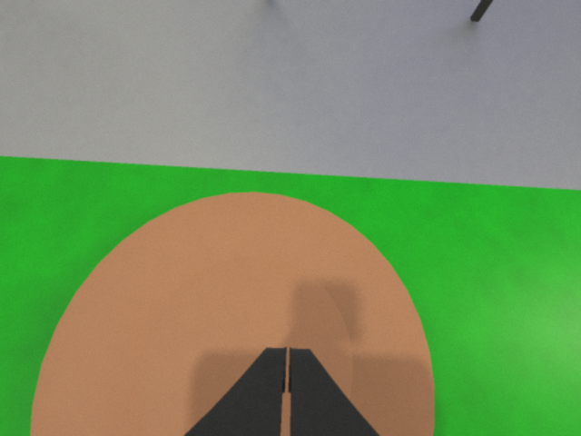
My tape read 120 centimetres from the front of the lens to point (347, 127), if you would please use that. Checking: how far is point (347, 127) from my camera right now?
The depth is 120 centimetres.

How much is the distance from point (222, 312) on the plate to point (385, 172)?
104.2 centimetres

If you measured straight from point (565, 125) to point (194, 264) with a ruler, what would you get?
I get 186.6 centimetres.

